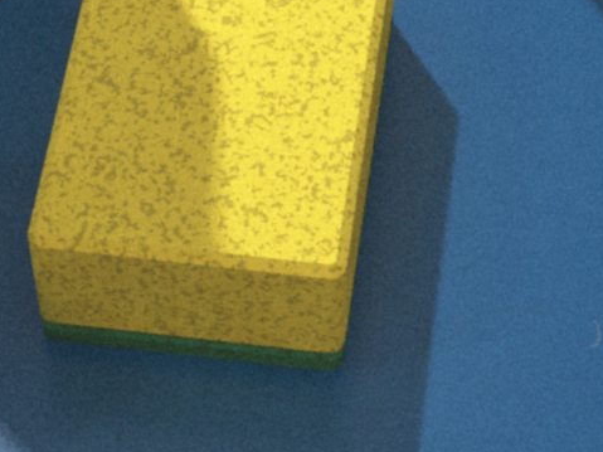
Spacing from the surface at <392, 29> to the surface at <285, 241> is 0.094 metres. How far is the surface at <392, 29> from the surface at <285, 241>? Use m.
0.094
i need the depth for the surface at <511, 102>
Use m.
0.55
